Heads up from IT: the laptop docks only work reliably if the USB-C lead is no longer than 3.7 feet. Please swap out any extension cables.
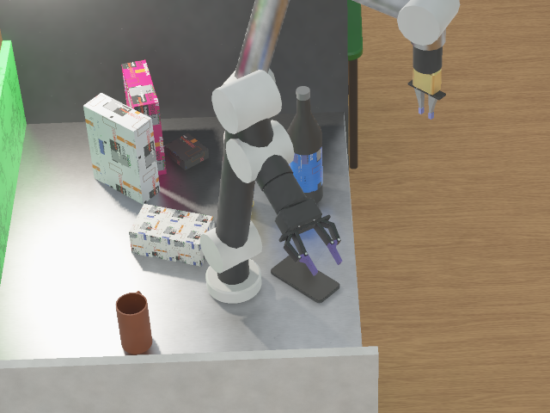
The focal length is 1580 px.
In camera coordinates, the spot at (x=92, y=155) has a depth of 11.9 feet.
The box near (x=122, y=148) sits 11.6 feet from the camera.
